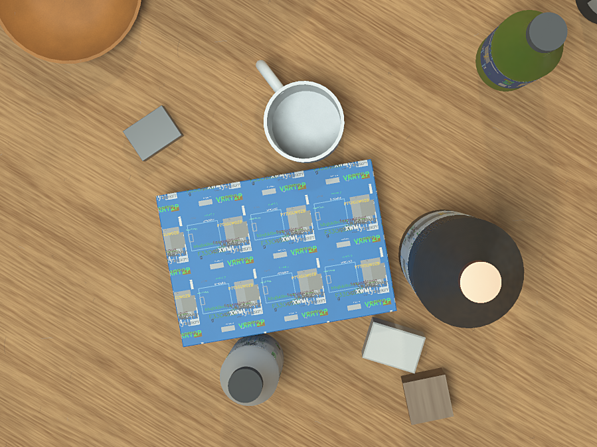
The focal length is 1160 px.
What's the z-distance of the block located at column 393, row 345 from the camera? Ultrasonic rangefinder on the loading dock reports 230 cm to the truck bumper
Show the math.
True size ≈ 5.5 cm
Opposite edges: (365, 336), (420, 353)
Size in the image = √((420 - 365)² + (353 - 336)²) = 58 px
Distance = focal length · true size / size in the image = 1160 · 5.5 / 58 = 110.0 cm
